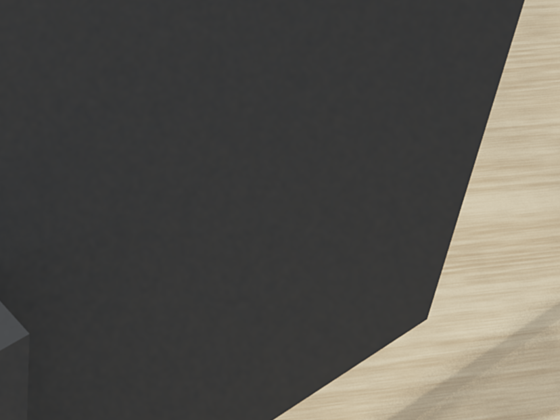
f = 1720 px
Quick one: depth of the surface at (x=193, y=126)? approximately 49.7 cm
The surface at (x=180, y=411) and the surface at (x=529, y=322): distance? approximately 27.8 cm
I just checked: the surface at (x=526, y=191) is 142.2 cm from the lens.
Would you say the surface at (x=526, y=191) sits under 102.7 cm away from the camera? no
